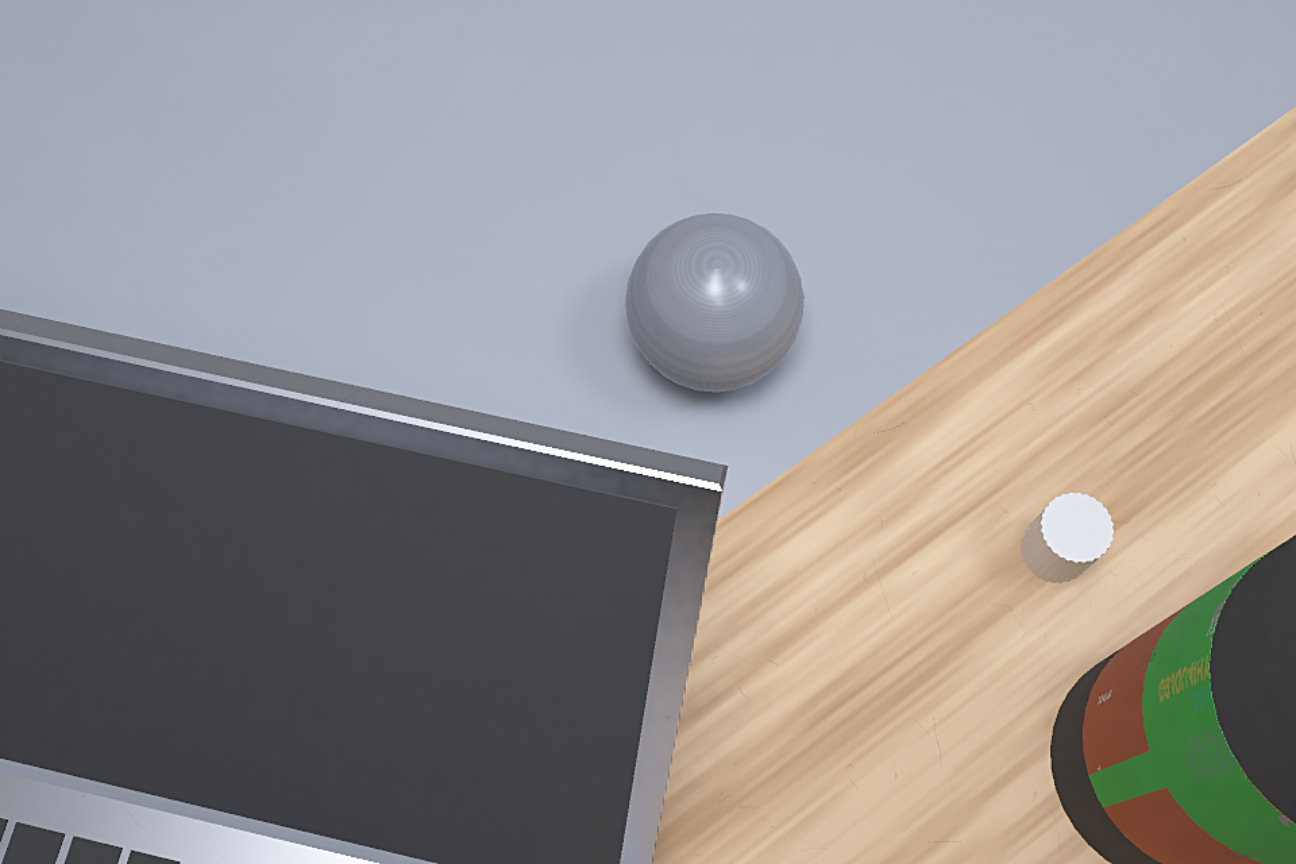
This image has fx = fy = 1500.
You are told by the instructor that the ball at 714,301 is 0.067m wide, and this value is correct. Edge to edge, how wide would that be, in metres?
0.067
